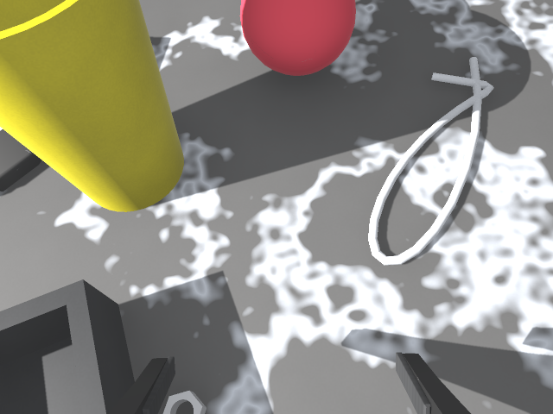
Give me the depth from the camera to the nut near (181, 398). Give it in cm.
about 15.4 cm
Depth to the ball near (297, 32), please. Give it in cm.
about 19.3 cm
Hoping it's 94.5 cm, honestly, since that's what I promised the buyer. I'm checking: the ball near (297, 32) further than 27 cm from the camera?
no
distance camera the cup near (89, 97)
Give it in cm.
about 13.4 cm
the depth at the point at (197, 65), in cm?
about 24.5 cm
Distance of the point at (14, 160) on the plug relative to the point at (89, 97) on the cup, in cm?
about 10.5 cm
